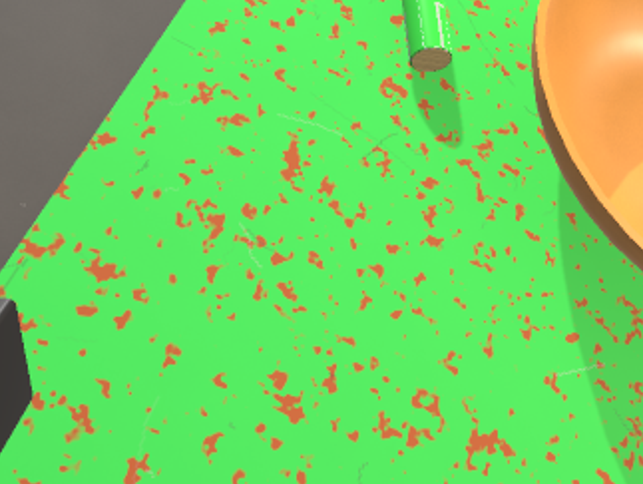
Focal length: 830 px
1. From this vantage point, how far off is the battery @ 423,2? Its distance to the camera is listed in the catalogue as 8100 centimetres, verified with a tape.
I think there's been a mix-up: it looks like 26.4 centimetres, not 8100 centimetres.
